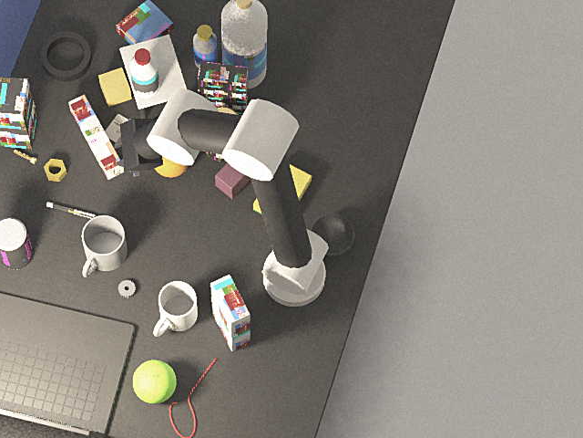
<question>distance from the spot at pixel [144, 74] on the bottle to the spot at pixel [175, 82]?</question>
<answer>0.12 m</answer>
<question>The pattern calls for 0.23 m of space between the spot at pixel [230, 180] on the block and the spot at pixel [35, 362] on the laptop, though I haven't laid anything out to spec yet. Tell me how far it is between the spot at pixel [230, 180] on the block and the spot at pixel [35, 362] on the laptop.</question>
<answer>0.51 m</answer>
